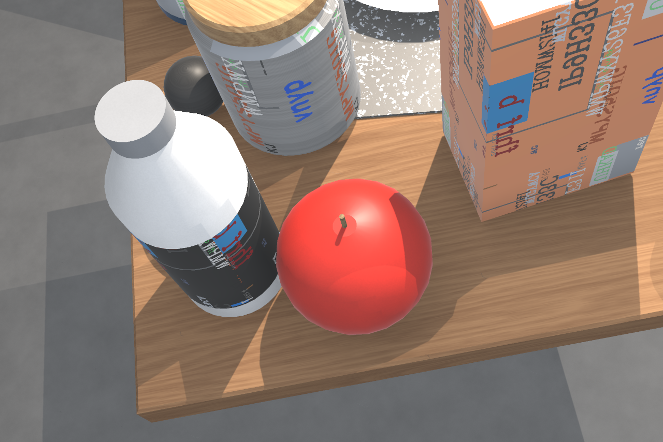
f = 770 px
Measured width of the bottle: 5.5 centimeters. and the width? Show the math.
True span ~ 5.5 cm (from the question)
So the width is 5.5 cm.
